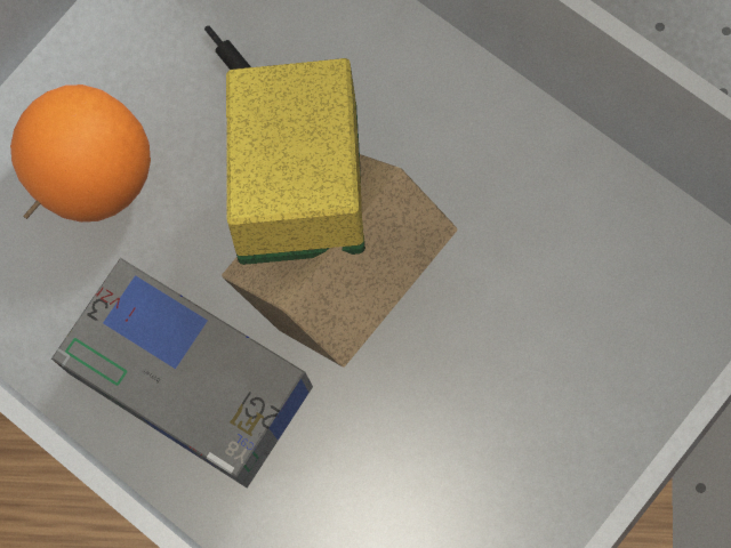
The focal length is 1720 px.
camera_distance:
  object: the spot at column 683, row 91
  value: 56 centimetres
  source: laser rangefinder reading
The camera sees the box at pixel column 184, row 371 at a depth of 61 centimetres.
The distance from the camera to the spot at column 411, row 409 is 62 centimetres.
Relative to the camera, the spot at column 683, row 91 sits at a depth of 56 centimetres.
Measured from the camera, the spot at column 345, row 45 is 66 centimetres away.
